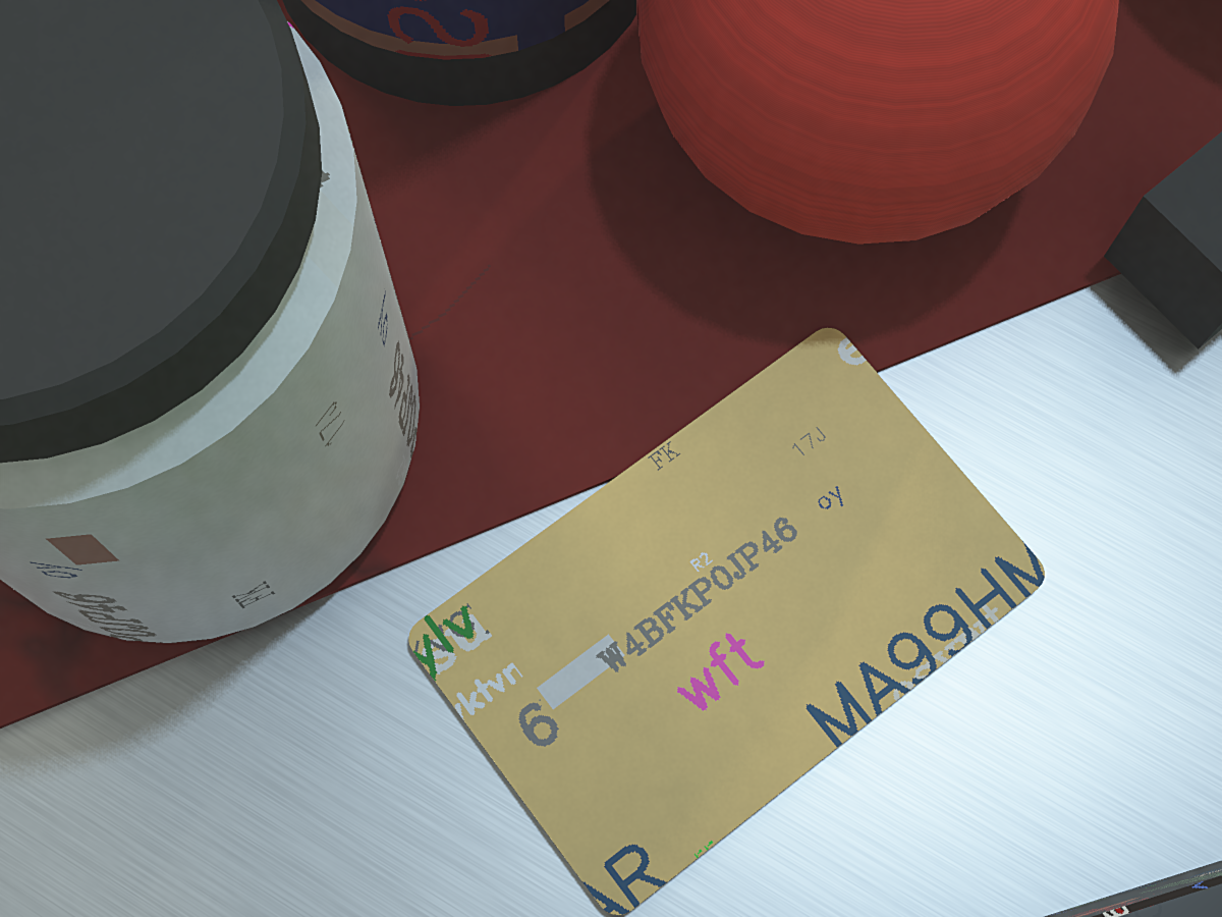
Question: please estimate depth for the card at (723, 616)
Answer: 260 millimeters

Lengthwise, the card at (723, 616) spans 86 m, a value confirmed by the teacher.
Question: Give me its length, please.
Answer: 86 m can't be right. It looks like about 86 millimeters.

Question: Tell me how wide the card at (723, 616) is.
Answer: 54 millimeters

